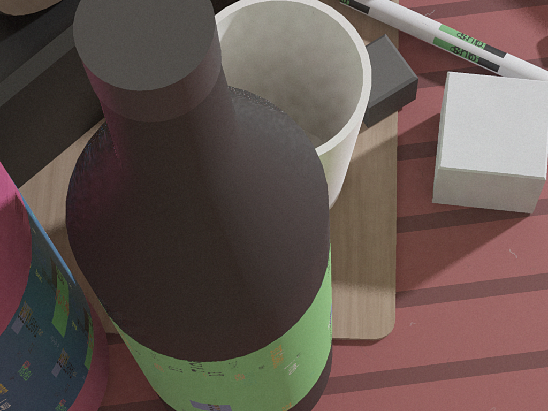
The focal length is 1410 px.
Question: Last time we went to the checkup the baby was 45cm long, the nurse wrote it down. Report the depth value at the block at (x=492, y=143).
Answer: approx. 56.3cm

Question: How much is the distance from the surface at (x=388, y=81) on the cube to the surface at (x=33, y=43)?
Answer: approx. 16.1cm

